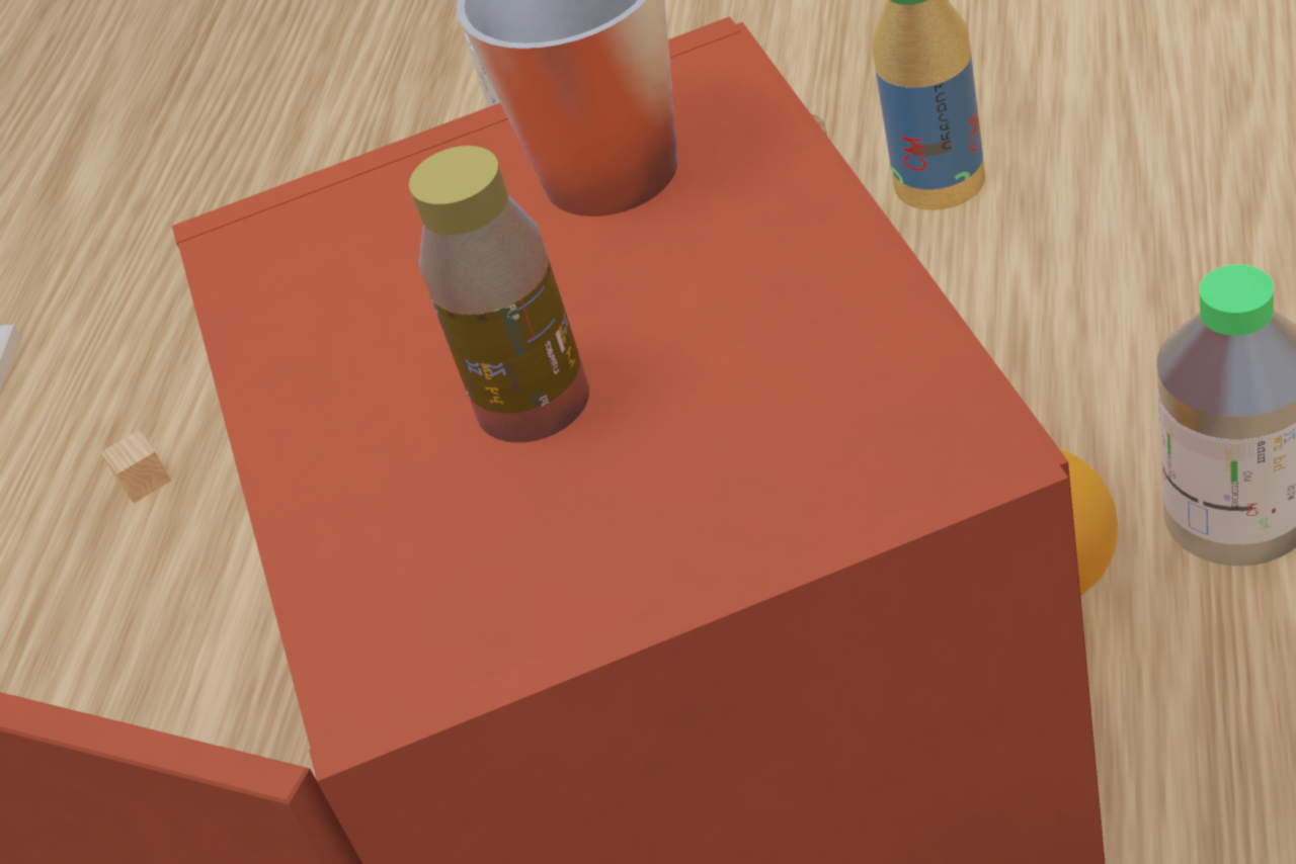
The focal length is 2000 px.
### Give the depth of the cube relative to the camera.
Around 108.2 centimetres

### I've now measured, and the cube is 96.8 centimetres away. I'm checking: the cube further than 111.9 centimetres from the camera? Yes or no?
No

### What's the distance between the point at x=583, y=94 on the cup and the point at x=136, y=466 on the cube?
Around 40.2 centimetres

